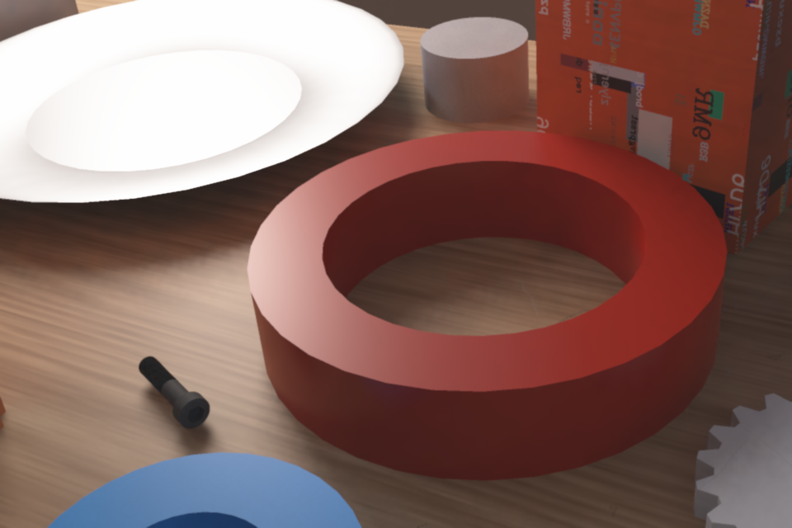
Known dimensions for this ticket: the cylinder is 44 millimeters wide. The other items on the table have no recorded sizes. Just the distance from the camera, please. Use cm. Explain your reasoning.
Real span = 4.4 cm (given)
Edge pixels: (422, 71), (528, 68)
Span in the image = sqrt((528 - 422)^2 + (71 - 68)^2) = 106 px
Focal length: about 1070 px
Depth = focal length * real span / span in the image = 1070 * 4.4 / 106 = 44.4 cm
